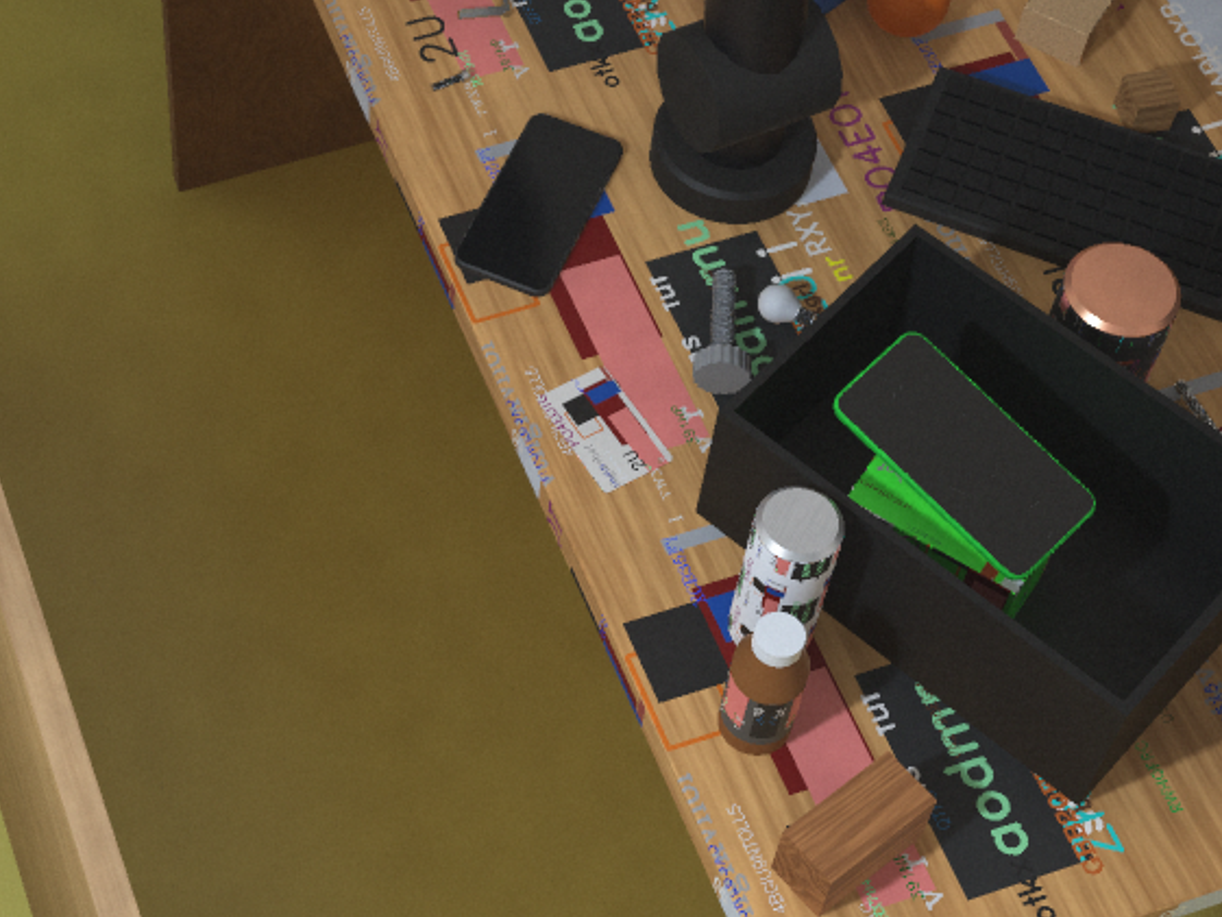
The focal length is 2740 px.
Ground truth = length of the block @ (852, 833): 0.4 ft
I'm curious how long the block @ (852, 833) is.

The span of the block @ (852, 833) along its longest direction is 0.4 ft.

